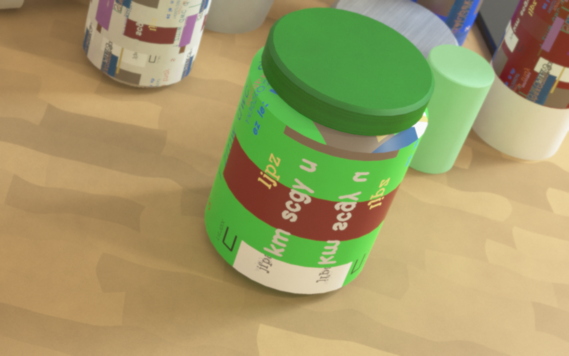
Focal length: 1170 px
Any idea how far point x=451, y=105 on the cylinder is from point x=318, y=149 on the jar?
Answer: around 15.6 centimetres
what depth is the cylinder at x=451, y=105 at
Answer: around 63.4 centimetres
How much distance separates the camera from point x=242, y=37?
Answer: around 71.8 centimetres
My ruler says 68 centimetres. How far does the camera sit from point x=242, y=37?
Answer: 68 centimetres
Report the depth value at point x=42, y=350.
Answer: around 47.1 centimetres
